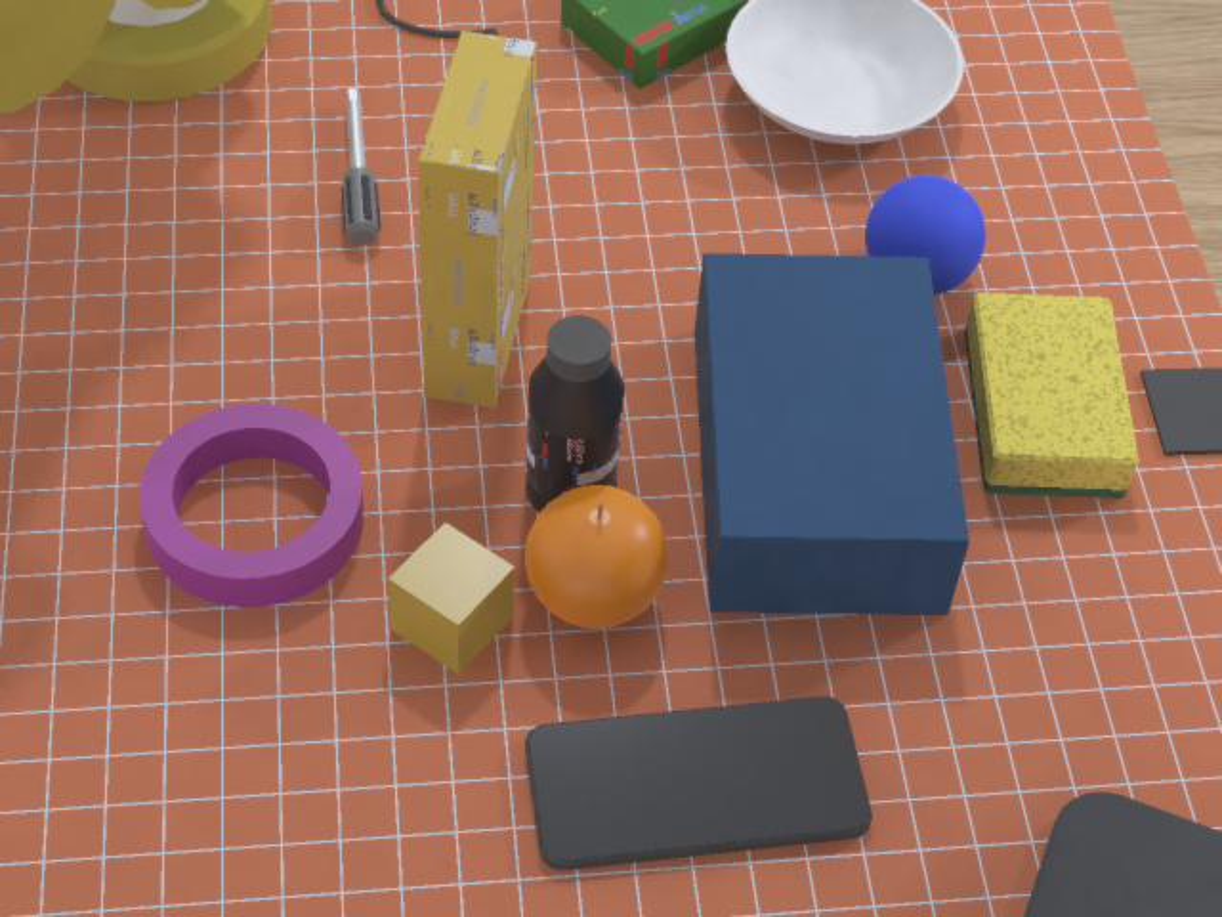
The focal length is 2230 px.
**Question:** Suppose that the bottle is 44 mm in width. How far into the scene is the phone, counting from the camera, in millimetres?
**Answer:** 1004 mm.

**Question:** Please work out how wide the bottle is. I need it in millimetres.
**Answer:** 44 mm.

